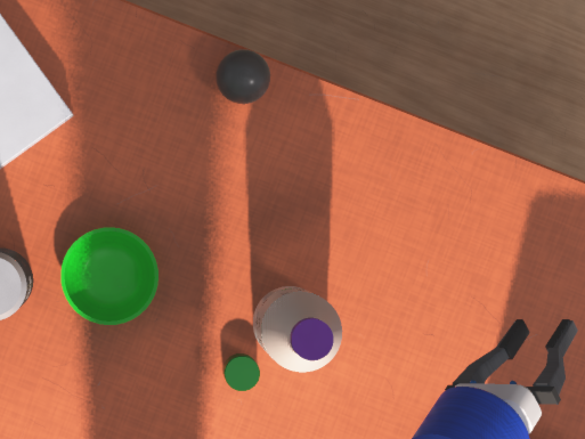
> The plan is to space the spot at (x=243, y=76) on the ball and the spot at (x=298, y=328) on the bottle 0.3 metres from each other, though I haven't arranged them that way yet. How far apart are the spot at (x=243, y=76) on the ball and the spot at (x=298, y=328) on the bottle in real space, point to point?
0.27 metres
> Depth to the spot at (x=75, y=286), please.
1.86 metres
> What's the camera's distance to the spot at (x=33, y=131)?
1.84 metres
